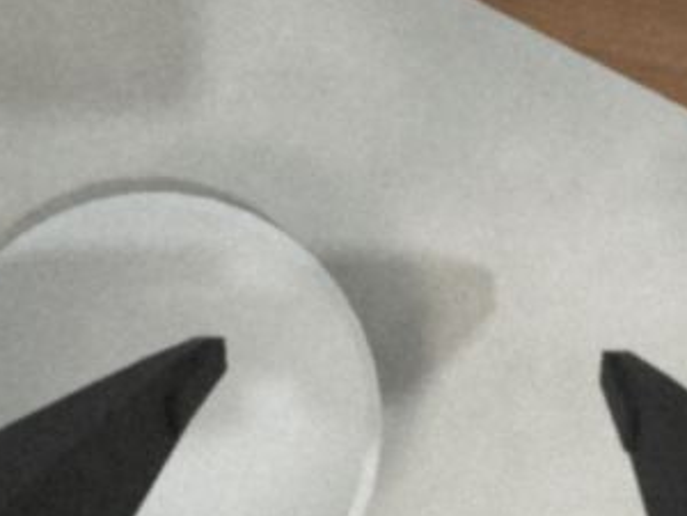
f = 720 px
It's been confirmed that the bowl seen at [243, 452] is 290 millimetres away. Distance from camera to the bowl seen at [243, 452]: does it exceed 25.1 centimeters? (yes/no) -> yes
